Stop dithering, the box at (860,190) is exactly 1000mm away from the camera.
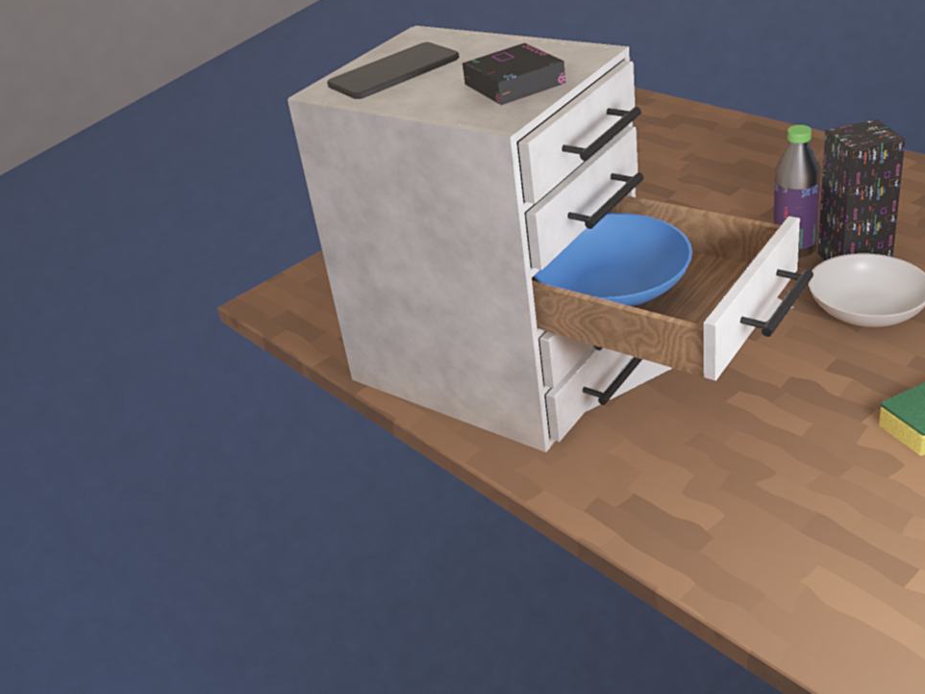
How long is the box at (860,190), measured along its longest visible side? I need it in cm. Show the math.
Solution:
Depth = 100.0 cm (given)
Endpoints: (858, 253), (866, 122)
Span in the image = sqrt((866 - 858)^2 + (253 - 122)^2) = 131 px
Focal length ≈ 1020 px
True span = depth * span in the image / focal length = 100.0 * 131 / 1020 = 12.8 cm
